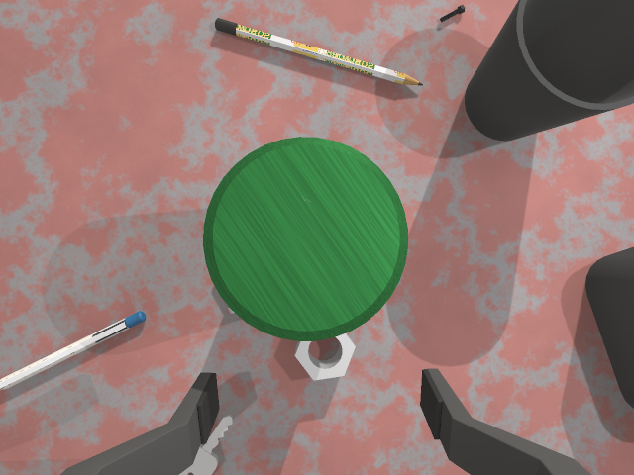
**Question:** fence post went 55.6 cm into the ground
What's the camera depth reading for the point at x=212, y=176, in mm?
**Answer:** approximately 228 millimeters

